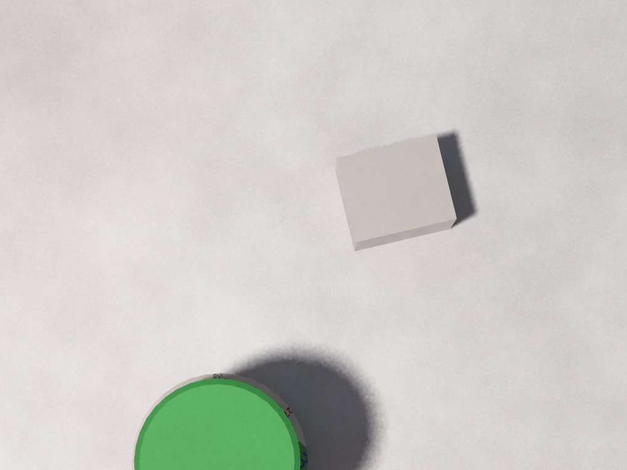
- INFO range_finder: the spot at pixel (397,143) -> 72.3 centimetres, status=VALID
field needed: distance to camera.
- 72.3 centimetres.
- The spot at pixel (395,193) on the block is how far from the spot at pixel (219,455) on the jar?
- About 14.1 centimetres.
